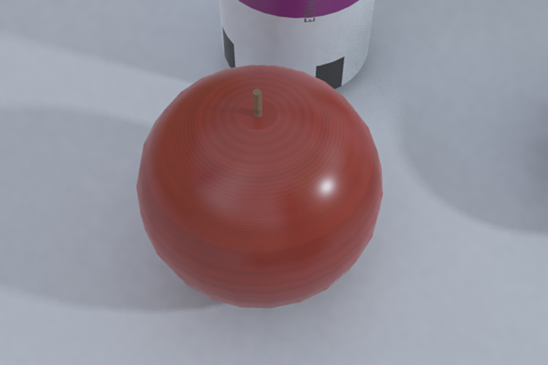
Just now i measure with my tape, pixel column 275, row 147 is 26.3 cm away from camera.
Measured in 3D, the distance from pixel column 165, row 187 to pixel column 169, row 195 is 0.3 cm.
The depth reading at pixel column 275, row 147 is 26.3 cm.
